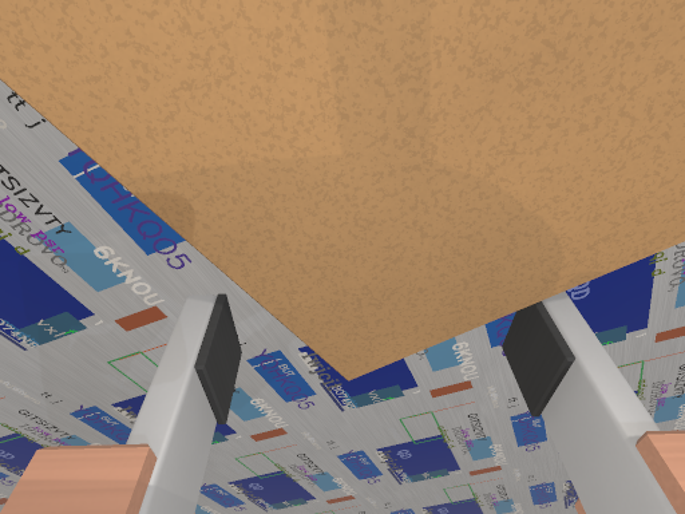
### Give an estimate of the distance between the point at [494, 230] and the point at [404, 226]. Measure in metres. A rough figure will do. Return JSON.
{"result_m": 0.02}

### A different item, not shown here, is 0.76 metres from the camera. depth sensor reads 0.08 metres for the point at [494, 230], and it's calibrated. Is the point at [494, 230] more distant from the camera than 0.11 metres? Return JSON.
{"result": false}

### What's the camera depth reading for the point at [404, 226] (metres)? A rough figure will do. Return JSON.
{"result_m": 0.08}

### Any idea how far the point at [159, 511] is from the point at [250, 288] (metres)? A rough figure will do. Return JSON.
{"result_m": 0.04}

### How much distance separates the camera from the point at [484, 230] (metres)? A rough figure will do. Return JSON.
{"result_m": 0.08}

